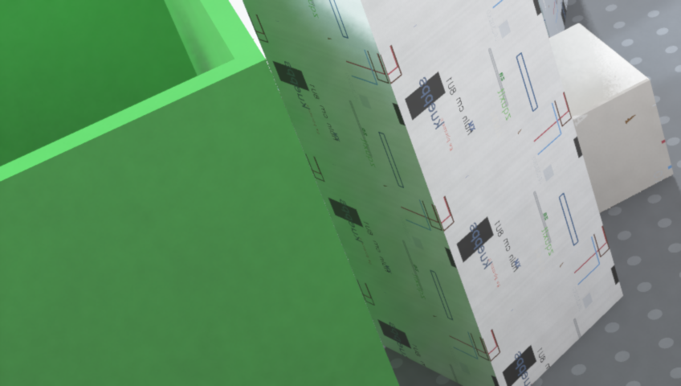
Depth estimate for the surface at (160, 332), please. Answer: around 495 millimetres
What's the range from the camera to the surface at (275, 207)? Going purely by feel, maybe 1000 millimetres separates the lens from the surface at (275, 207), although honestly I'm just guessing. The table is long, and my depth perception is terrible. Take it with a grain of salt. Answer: around 486 millimetres
